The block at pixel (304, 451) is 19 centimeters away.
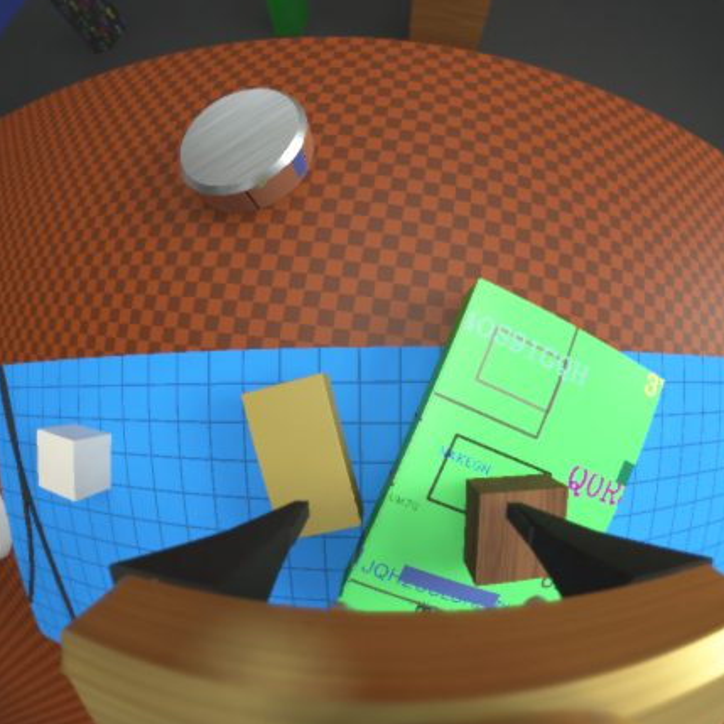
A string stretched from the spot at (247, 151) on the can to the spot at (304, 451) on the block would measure 17.5 centimeters.
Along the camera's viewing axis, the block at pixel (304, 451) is 19 centimeters out.
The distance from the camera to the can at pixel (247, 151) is 19.5 centimeters.
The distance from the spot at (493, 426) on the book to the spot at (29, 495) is 36.5 centimeters.
